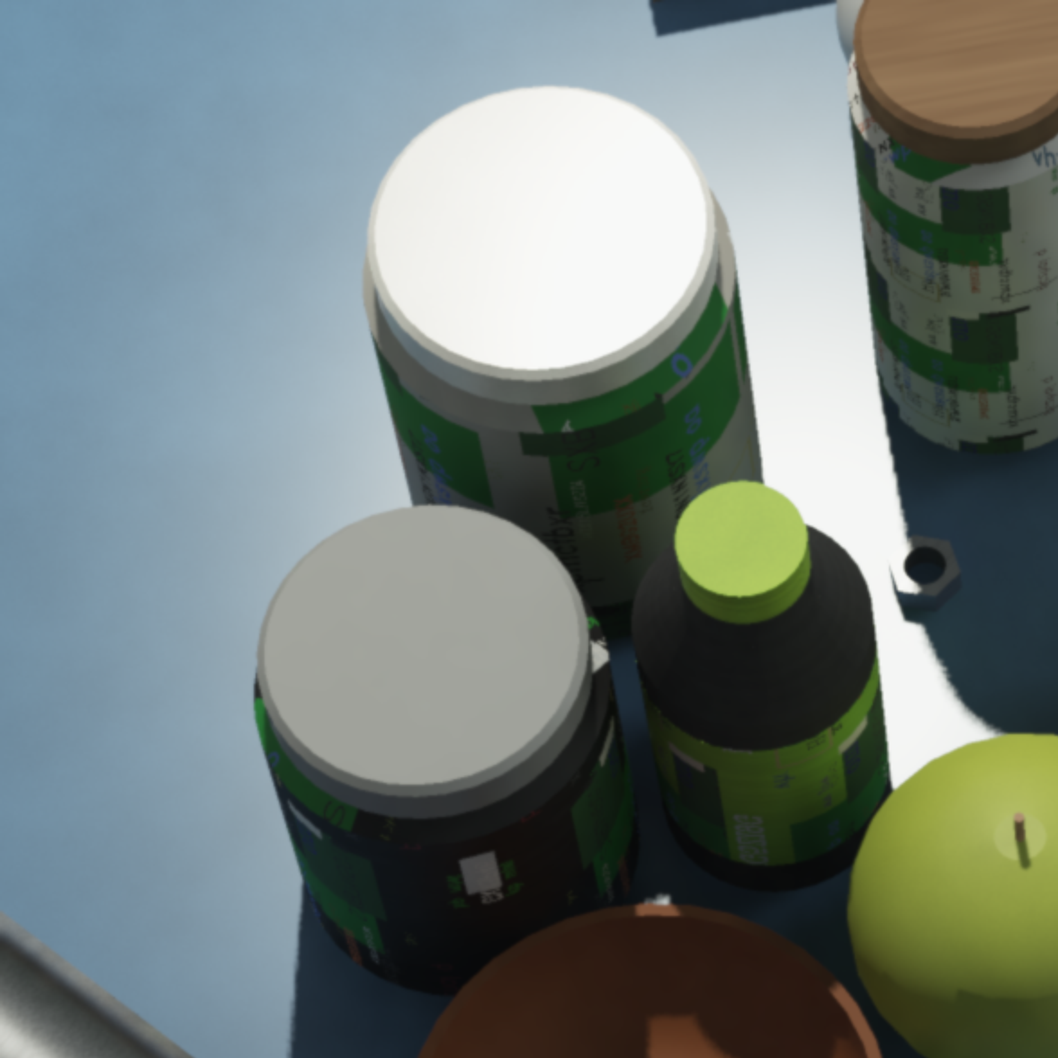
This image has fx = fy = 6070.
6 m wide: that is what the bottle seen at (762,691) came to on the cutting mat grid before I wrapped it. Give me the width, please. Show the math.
6 m can't be right, so I'll go by the picture.
Depth ≈ 141.6 cm
Edges: (643, 700), (881, 672)
Size in the image = √((881 − 643)² + (700 − 672)²) = 240 px
True size = depth × size in the image / focal length = 141.6 × 240 / 6070 = 5.6 cm
